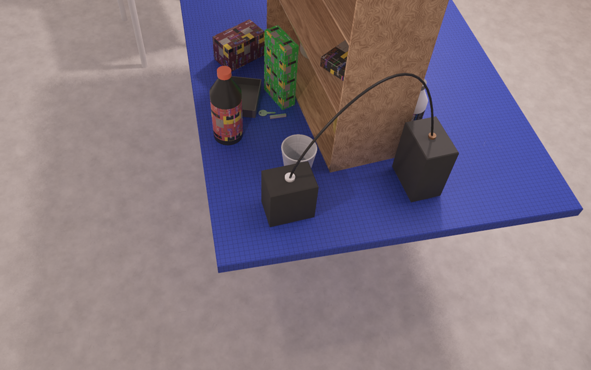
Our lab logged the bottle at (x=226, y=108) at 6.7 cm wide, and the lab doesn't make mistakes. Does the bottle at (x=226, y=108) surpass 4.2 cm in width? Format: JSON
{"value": true}
